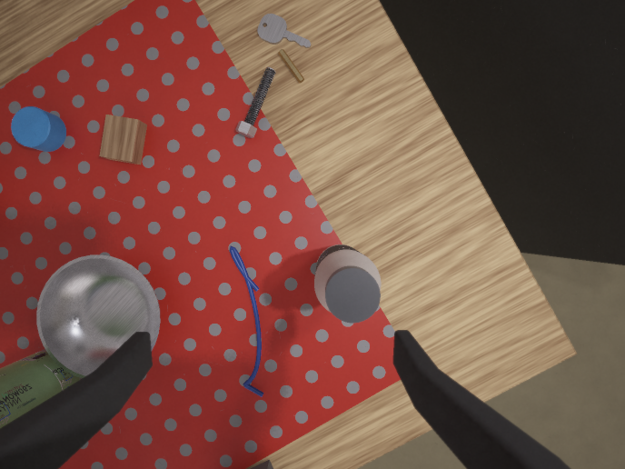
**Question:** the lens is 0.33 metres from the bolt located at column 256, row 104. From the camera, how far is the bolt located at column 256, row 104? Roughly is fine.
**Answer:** 0.33 metres

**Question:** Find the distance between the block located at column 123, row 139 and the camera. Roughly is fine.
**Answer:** 0.33 metres

